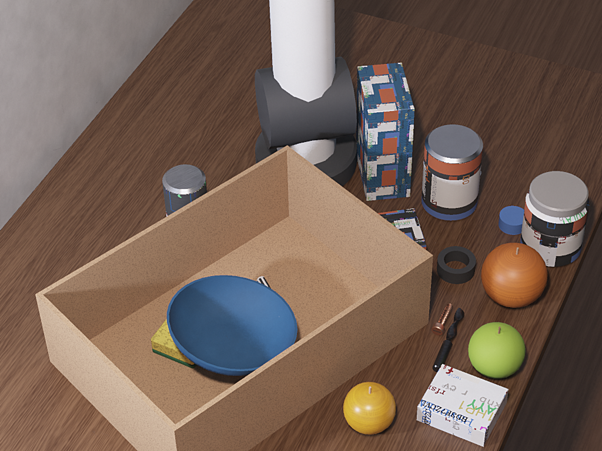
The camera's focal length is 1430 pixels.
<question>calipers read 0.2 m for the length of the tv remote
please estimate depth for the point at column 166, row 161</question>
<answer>1.96 m</answer>
